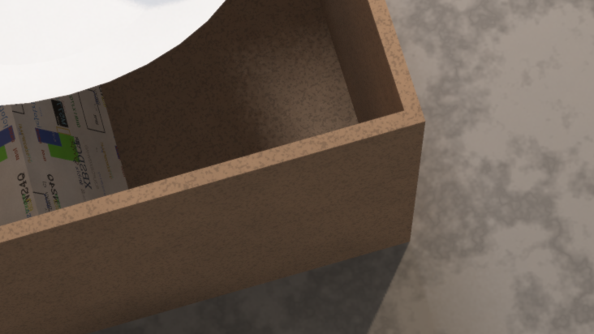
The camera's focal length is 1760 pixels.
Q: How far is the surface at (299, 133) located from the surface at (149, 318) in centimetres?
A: 14.3
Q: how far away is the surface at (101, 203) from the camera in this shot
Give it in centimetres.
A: 82.2
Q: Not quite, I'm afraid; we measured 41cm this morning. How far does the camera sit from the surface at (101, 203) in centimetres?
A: 41
